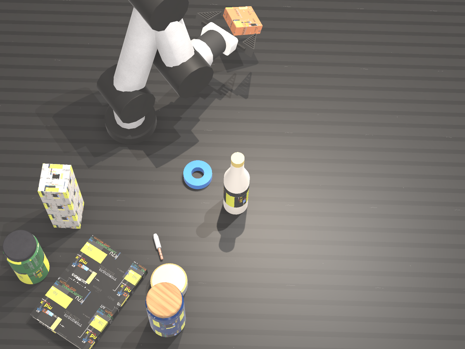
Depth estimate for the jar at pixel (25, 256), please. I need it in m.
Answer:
That's 1.7 metres.
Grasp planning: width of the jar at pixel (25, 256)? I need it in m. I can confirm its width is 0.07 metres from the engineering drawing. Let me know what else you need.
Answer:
0.07 metres wide.
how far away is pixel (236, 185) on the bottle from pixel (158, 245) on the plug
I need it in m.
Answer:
It comes to 0.23 metres.
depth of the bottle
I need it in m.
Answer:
1.66 metres.
